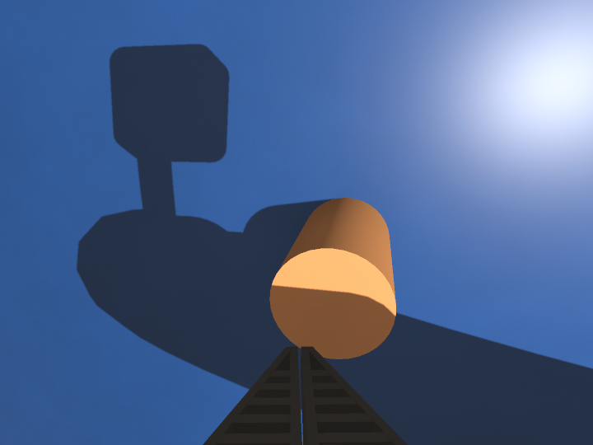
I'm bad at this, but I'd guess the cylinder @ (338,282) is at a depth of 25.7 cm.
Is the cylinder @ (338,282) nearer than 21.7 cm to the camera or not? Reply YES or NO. YES
